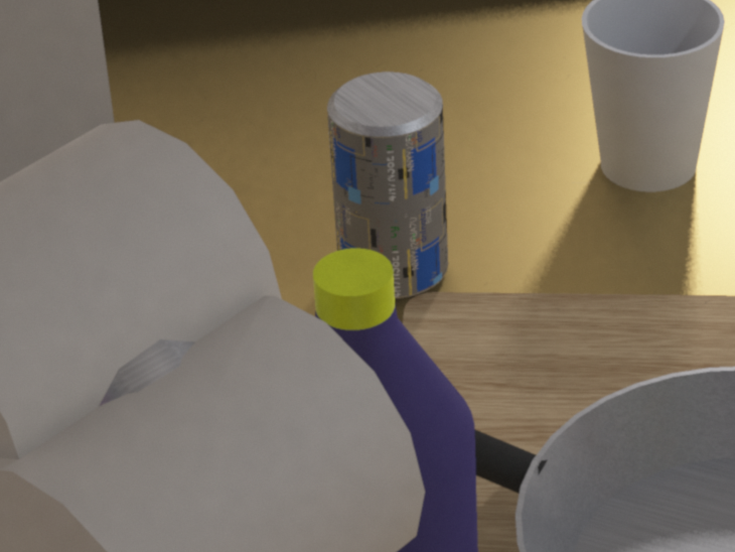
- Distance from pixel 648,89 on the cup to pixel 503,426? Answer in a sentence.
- Taking depth into account, pixel 648,89 on the cup and pixel 503,426 are 24.6 cm apart.
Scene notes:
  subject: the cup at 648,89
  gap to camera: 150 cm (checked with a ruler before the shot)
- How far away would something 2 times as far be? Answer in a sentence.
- That comes to 300 cm.
